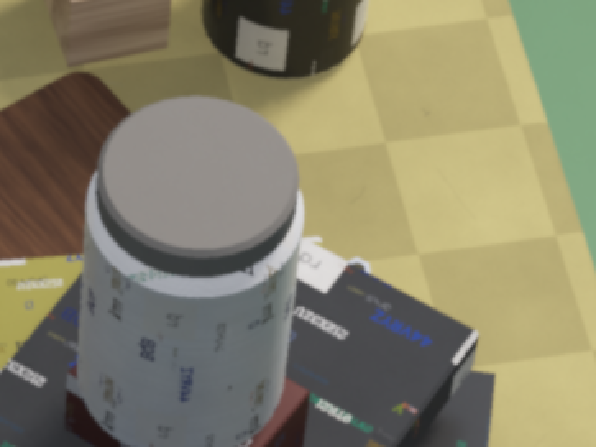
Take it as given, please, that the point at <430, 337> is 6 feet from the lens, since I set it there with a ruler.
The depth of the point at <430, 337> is 6 feet.
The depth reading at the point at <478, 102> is 7 feet.
